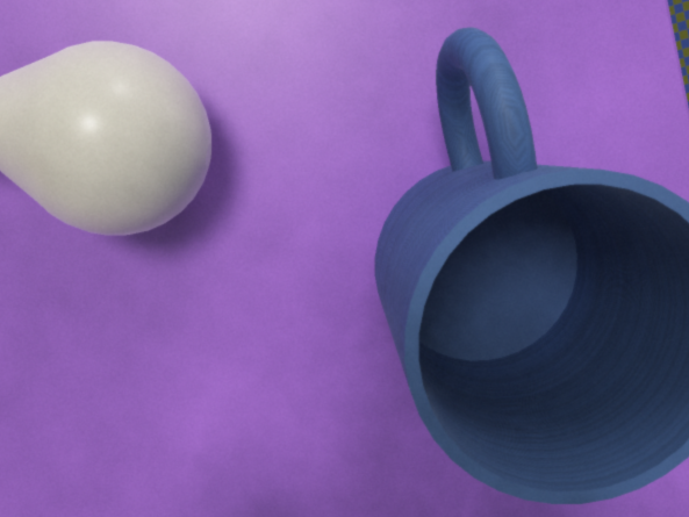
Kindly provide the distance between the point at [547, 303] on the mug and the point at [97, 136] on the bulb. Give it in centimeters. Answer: 15.6
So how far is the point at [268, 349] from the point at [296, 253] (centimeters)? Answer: 3.6
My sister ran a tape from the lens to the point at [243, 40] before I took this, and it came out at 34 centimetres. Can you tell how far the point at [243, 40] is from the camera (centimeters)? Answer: 34
